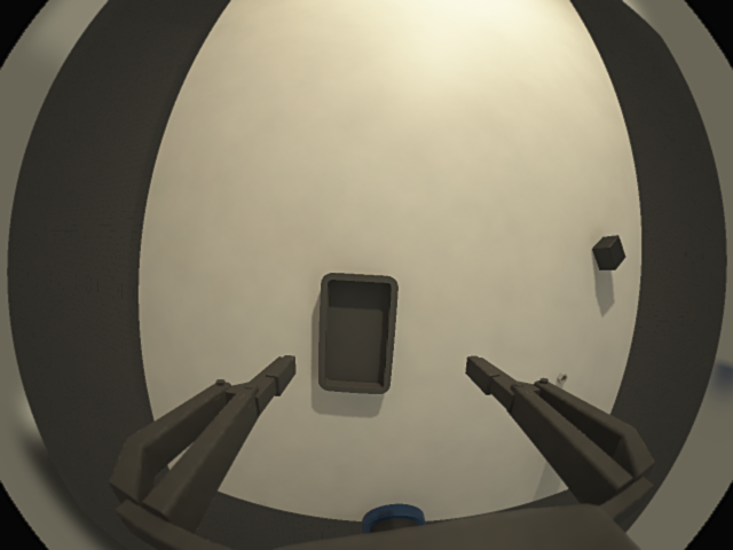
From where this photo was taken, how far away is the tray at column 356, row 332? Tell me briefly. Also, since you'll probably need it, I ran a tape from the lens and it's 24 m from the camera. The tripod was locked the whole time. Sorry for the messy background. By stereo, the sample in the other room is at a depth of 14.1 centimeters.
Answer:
It looks closer to 24.5 centimeters, so I'd double-check that 24 m.
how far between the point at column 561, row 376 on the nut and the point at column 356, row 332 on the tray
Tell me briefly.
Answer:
approx 26 centimeters
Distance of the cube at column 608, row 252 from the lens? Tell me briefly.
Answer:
About 21.6 centimeters from the camera.
